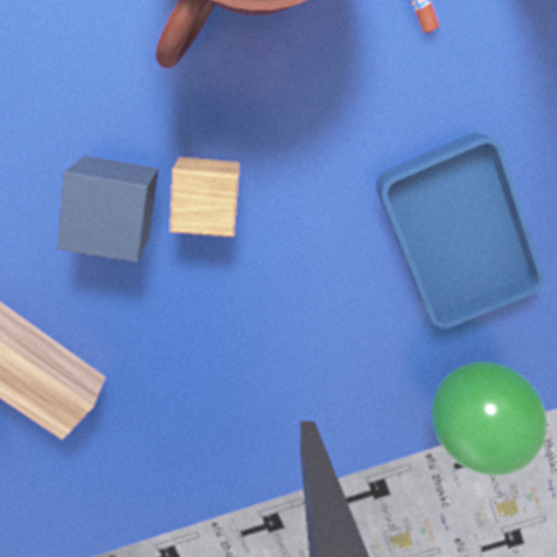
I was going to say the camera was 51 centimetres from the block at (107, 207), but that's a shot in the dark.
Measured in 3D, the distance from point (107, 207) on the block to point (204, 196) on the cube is 5 centimetres.
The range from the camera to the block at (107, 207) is 31 centimetres.
